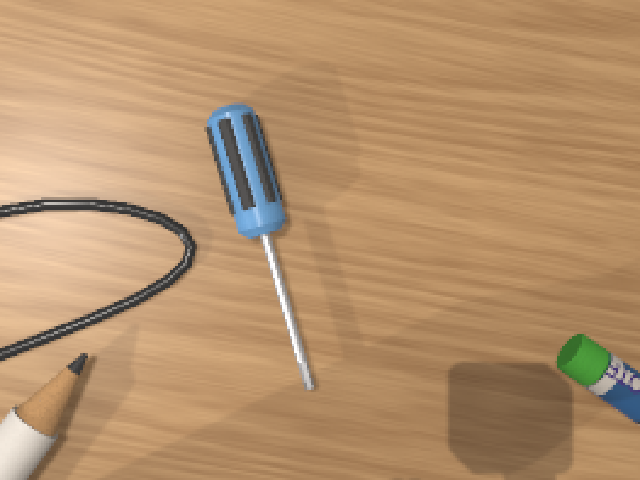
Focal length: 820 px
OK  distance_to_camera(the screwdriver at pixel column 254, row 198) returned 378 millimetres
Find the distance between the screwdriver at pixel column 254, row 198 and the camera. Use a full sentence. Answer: Along the camera's viewing axis, the screwdriver at pixel column 254, row 198 is 378 millimetres out.
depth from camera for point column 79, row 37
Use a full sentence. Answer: The distance between the lens and point column 79, row 37 is 395 millimetres.
